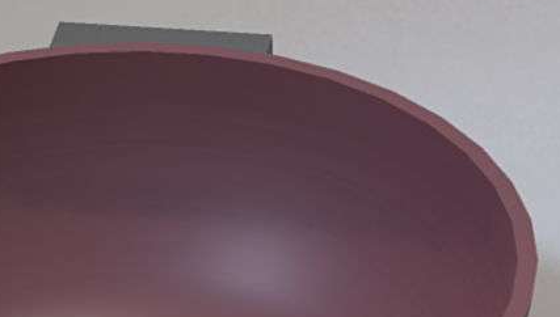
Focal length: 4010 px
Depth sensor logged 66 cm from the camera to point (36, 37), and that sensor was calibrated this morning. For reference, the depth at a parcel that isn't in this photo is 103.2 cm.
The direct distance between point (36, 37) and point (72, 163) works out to 7.8 cm.
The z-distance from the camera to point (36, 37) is 66 cm.
